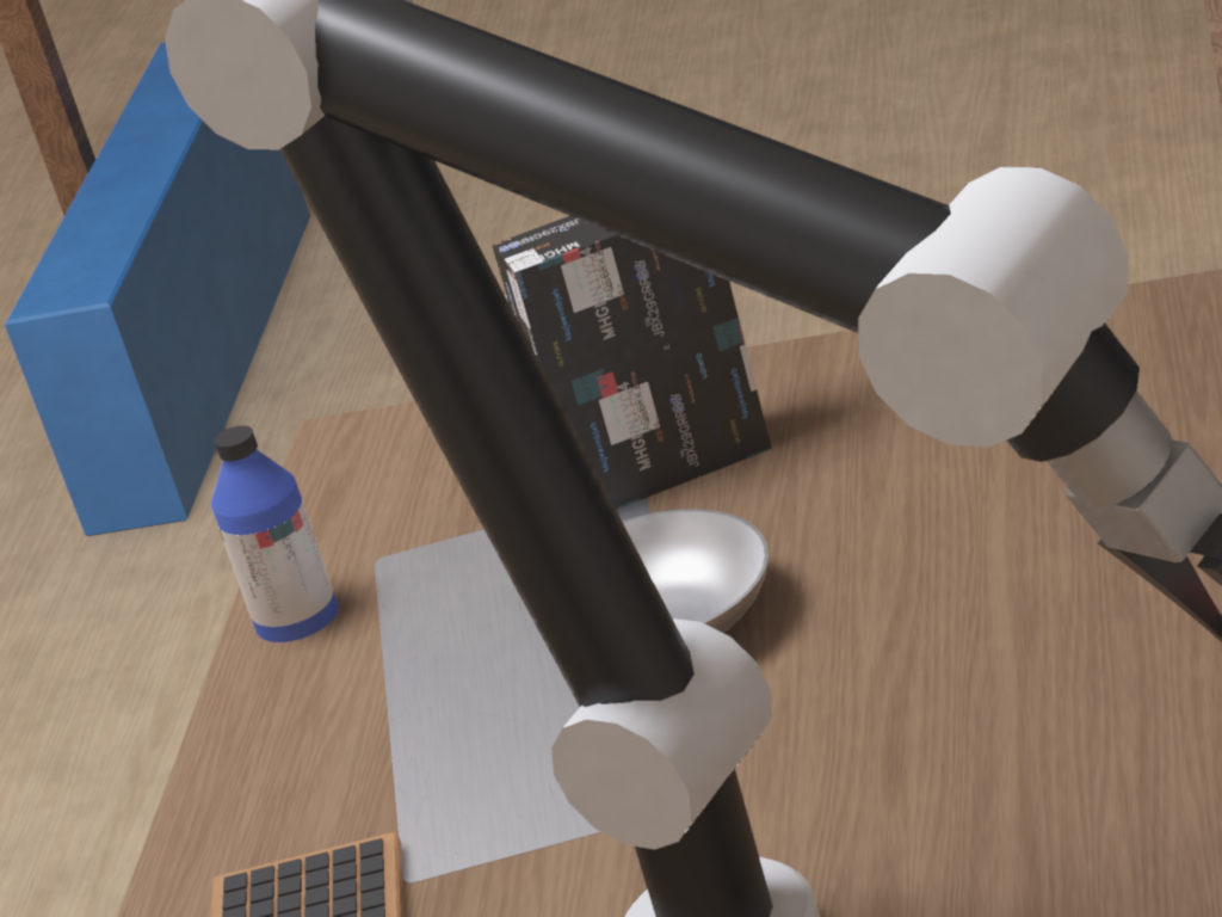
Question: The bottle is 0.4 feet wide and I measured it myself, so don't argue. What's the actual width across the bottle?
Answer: 0.4 feet

